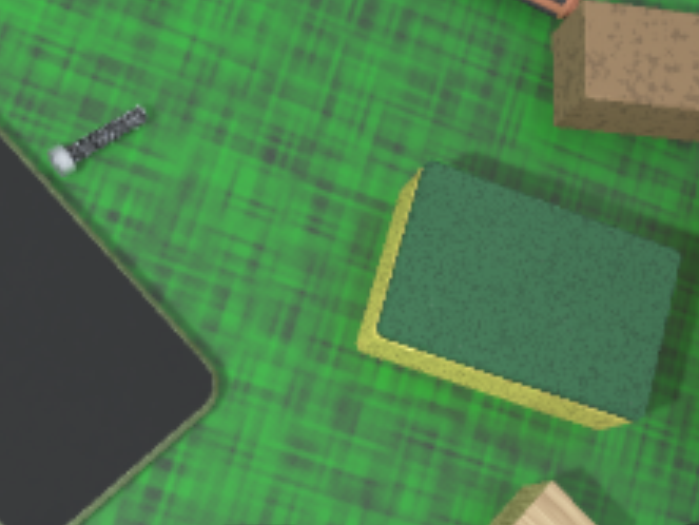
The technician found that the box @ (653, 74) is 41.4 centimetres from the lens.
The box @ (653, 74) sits 41.4 centimetres from the camera.
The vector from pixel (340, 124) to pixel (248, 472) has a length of 11.7 centimetres.
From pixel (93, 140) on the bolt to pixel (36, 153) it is 1.8 centimetres.
